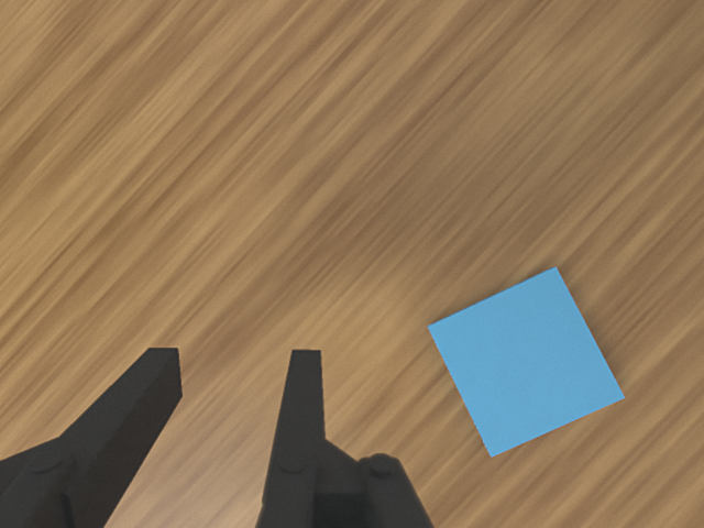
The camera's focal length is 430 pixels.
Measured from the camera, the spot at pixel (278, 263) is 17.1 cm away.
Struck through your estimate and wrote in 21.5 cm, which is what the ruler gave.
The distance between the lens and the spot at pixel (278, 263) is 21.5 cm.
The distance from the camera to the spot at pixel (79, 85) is 23.2 cm.
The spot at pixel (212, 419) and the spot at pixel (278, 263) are 8.4 cm apart.
